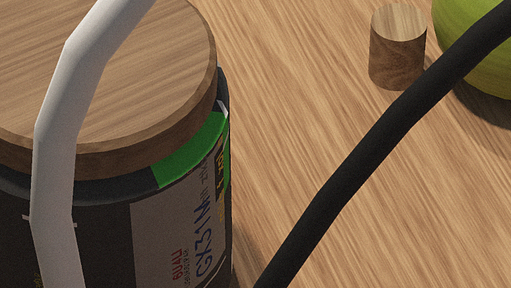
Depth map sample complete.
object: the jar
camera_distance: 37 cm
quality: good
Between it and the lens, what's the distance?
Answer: 37 cm
